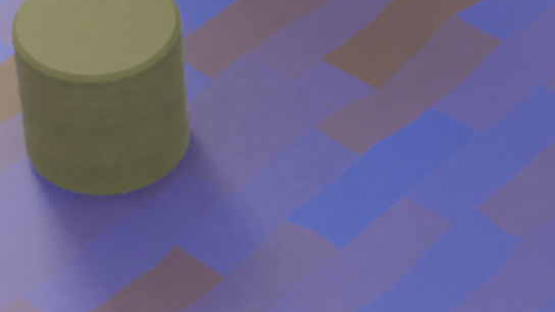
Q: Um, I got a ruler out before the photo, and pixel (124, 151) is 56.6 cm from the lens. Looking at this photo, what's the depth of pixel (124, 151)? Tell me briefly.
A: 56.6 cm from the camera.
